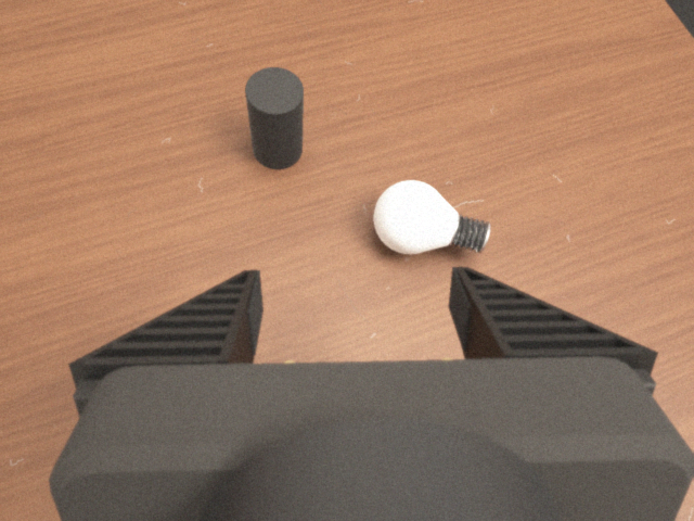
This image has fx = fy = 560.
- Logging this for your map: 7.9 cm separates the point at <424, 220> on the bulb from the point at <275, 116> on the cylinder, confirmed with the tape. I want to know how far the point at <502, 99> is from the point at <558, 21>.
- about 7.4 cm
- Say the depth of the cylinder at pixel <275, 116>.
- about 24.4 cm
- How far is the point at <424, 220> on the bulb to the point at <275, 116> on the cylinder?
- 7.9 cm
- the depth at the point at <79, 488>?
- about 9 cm
